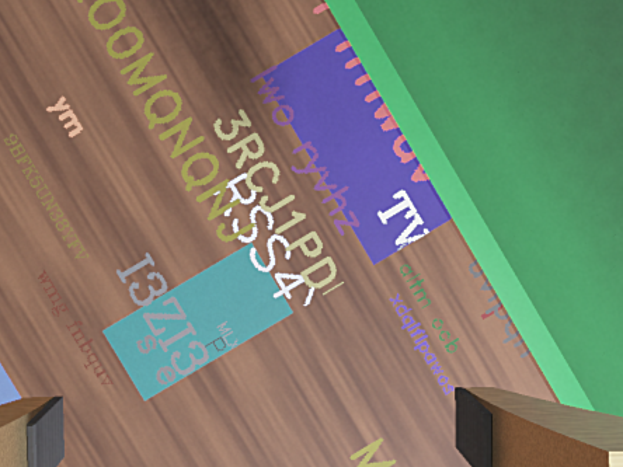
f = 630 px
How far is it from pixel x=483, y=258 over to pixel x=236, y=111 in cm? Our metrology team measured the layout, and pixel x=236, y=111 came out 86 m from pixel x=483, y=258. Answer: I think there's been a mix-up: it looks like 86.3 centimeters, not 86 m.
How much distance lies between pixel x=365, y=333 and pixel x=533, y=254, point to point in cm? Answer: roughly 73.5 centimeters
